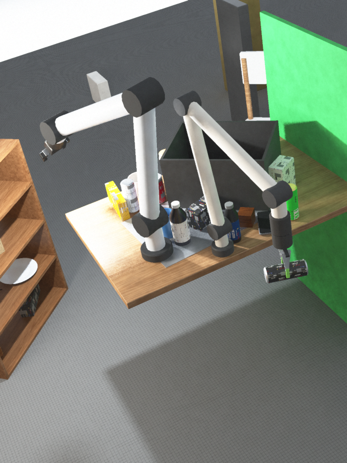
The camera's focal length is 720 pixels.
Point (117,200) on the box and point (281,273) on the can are 2.7 feet apart.
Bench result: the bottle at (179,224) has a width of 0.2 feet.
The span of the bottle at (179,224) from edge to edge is 0.2 feet.
